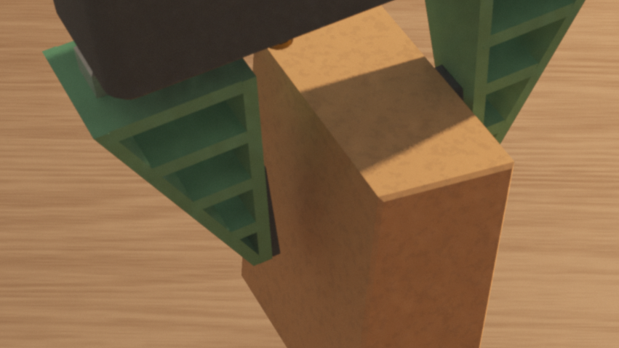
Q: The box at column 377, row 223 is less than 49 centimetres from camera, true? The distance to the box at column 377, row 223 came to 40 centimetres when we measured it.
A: yep
